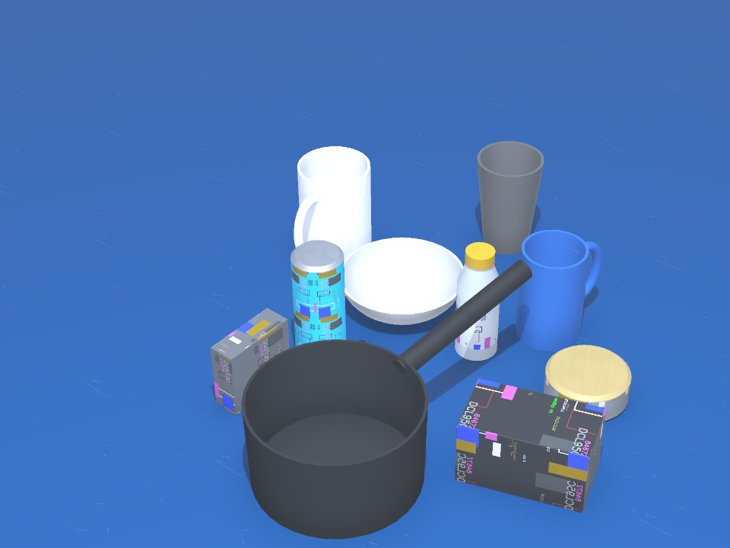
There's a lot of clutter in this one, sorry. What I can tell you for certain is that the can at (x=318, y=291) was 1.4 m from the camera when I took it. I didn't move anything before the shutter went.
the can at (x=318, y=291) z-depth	1.4 m
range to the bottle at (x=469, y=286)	1.42 m
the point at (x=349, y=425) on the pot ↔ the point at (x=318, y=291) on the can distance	0.14 m
